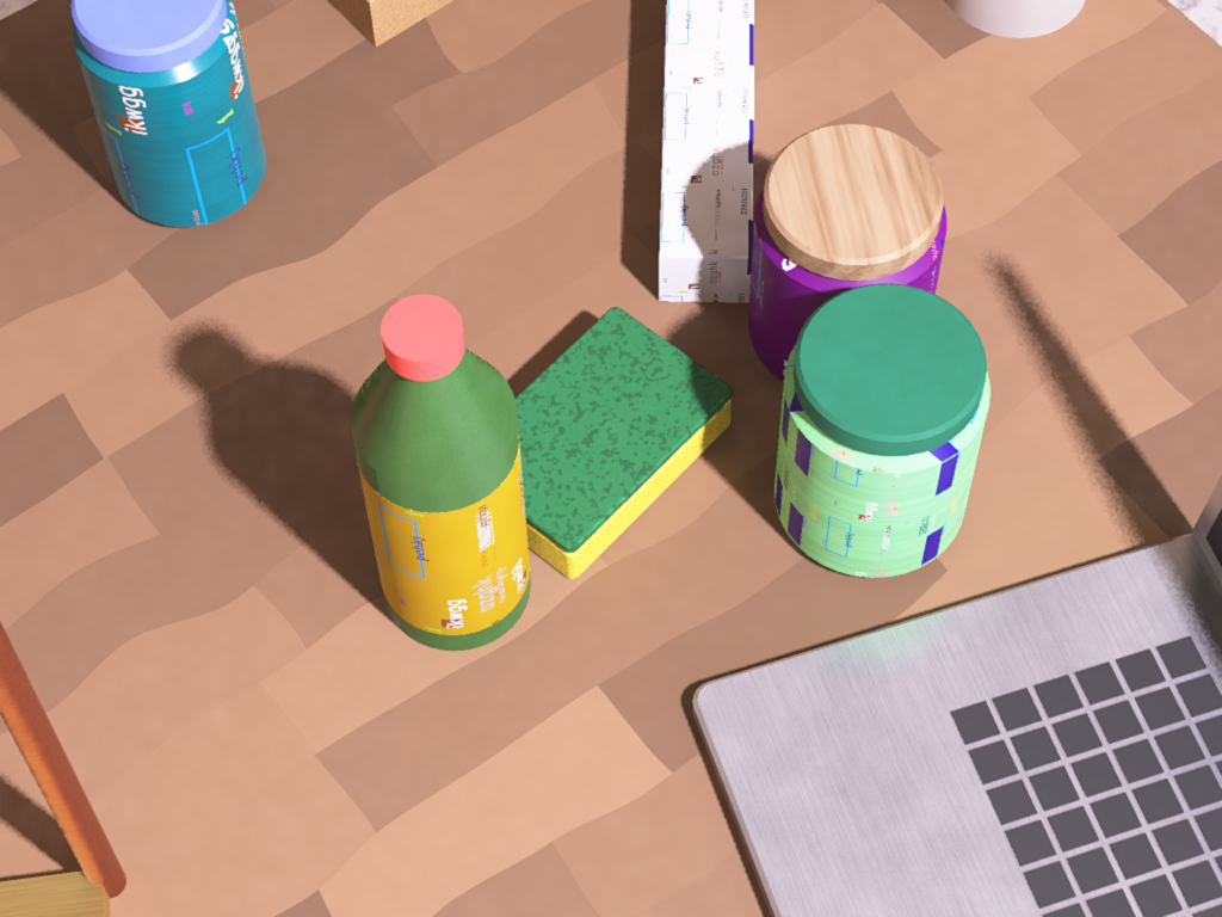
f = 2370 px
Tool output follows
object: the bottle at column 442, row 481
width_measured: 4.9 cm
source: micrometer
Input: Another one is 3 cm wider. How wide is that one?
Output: 7.9 cm
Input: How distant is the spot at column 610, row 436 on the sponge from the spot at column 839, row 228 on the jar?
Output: 10.7 cm
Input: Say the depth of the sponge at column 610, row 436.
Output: 81.9 cm
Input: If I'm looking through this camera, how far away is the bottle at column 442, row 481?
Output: 71 cm
